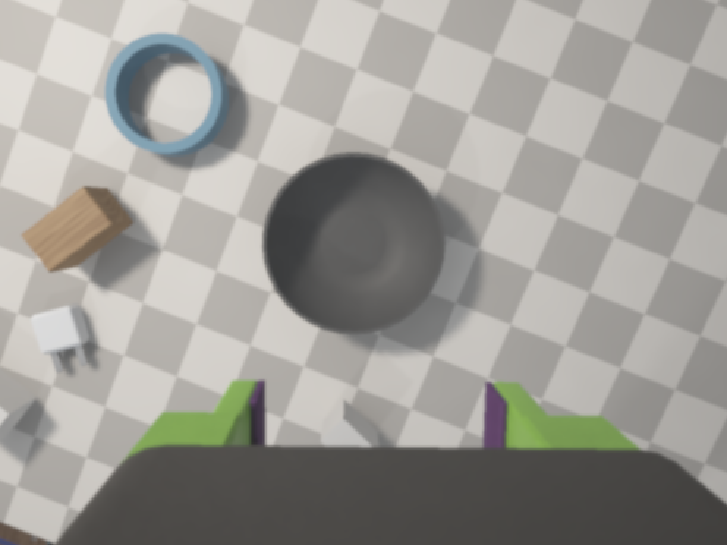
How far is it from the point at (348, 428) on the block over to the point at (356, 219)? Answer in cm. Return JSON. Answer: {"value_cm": 16.7}
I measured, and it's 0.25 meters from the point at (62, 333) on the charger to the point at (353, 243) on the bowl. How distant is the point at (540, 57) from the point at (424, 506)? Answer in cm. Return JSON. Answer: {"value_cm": 41.6}
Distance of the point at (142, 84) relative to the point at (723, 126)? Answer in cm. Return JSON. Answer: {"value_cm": 46.7}
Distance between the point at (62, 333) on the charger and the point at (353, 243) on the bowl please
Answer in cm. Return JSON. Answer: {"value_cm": 25}
